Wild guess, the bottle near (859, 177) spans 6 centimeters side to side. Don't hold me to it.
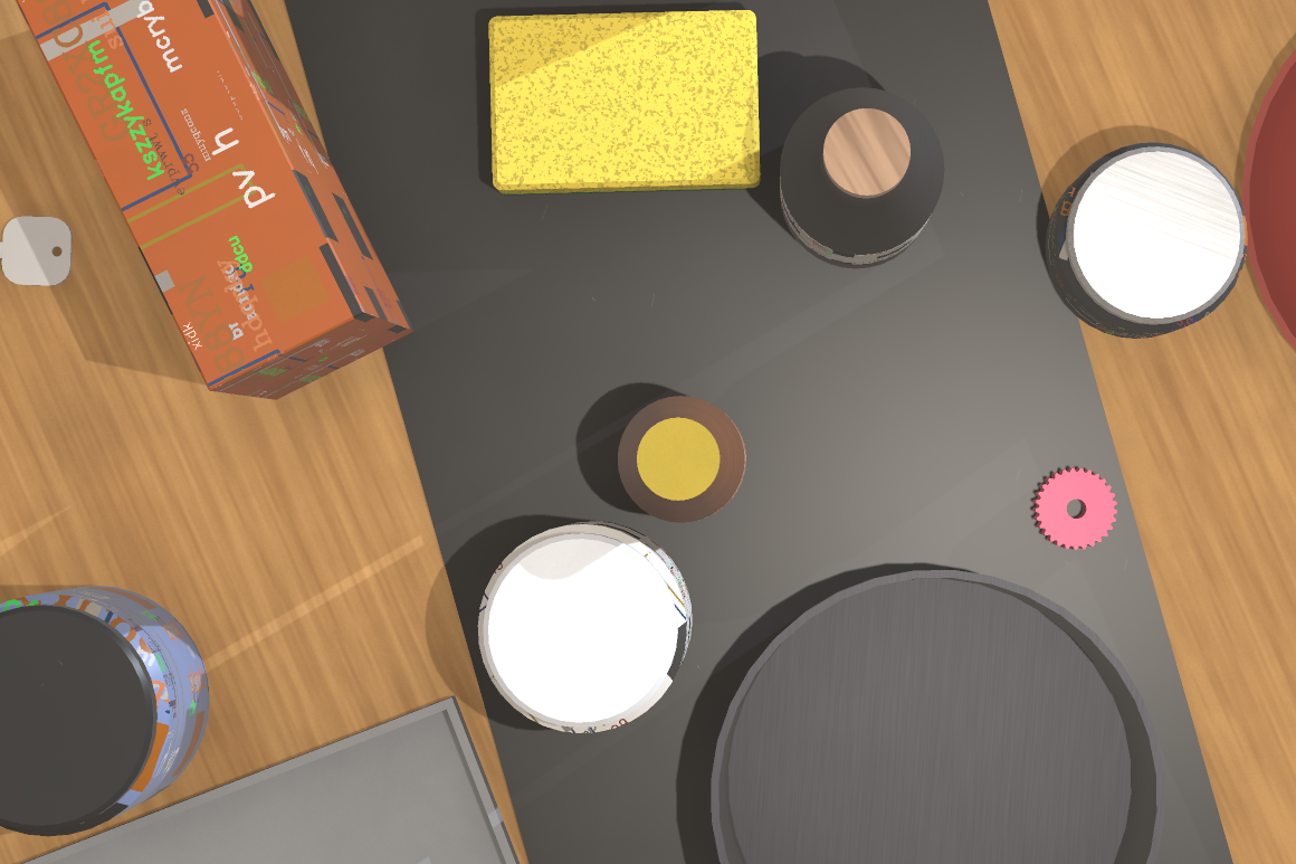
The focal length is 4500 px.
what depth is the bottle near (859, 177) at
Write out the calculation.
True span ~ 5.9 cm
Edge pixels: (780, 177), (943, 177)
Span in pixels = 943 - 780 = 163 px
Distance = focal length * true span / span in pixels = 4500 * 5.9 / 163 = 162.9 cm
